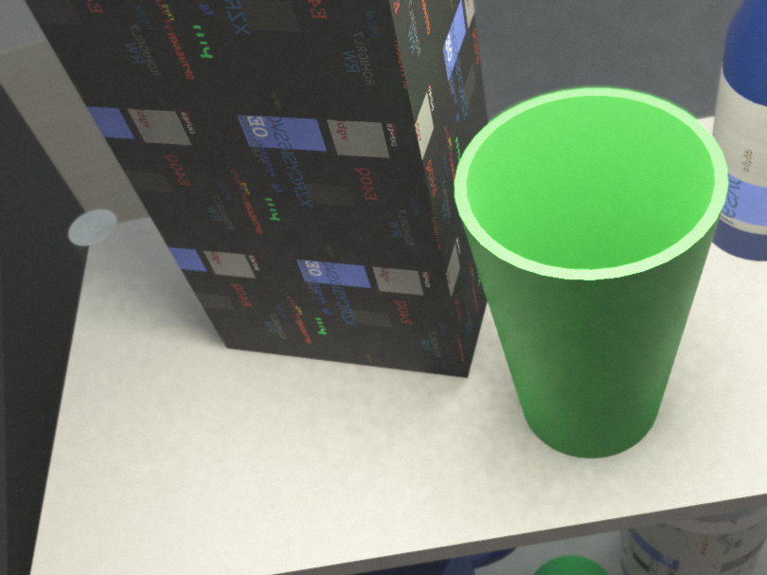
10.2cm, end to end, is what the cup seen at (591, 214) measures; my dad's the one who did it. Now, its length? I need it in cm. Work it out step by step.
Real size = 10.2 cm, as given
There's nothing to calculate: the length is 10.2 cm.
